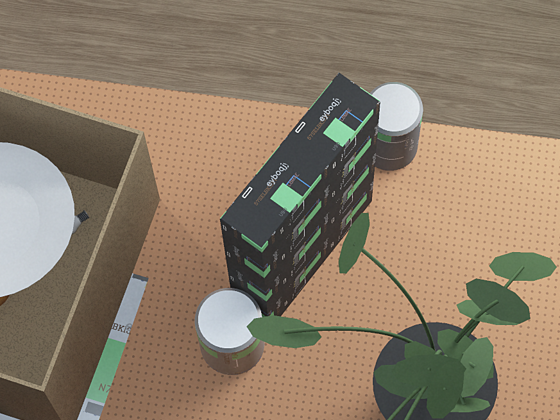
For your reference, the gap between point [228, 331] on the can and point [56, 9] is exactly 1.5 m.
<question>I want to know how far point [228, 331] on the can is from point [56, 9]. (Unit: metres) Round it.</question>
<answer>1.5 m</answer>
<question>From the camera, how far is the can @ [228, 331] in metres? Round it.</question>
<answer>2.3 m from the camera.</answer>
